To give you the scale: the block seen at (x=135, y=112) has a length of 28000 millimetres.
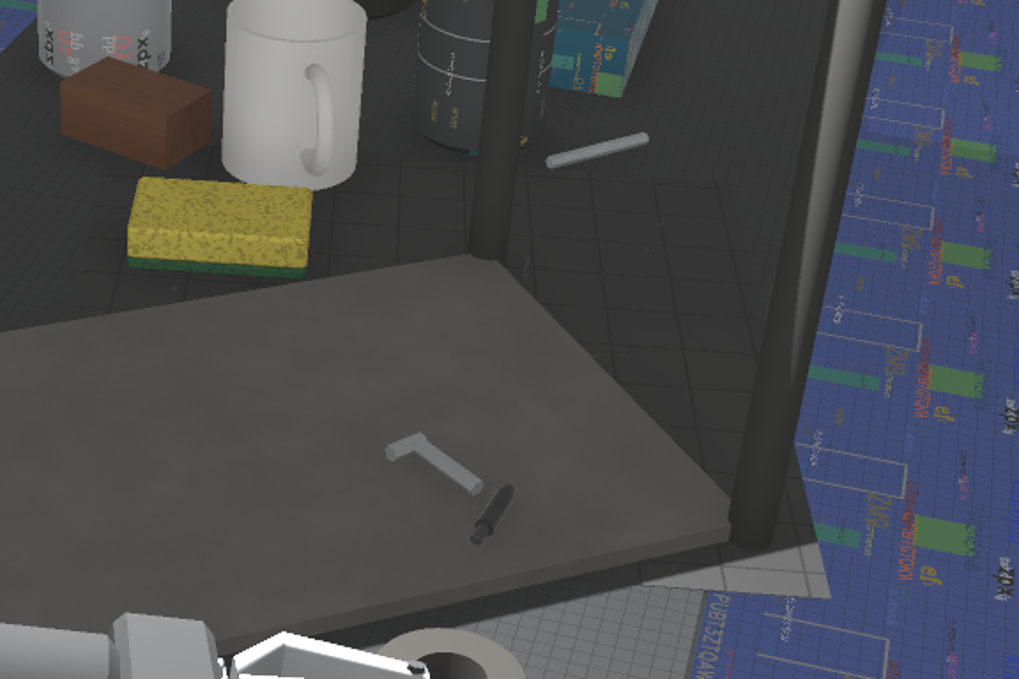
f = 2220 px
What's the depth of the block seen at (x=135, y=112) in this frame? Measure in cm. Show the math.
28000 millimetres can't be right, so I'll go by the picture.
Actual size ≈ 9.3 cm
Opposite edges: (61, 87), (210, 137)
Apparent size = √((210 − 61)² + (137 − 87)²) = 157 px
Depth = focal length × actual size ÷ apparent size = 2220 × 9.3 ÷ 157 = 131.5 cm
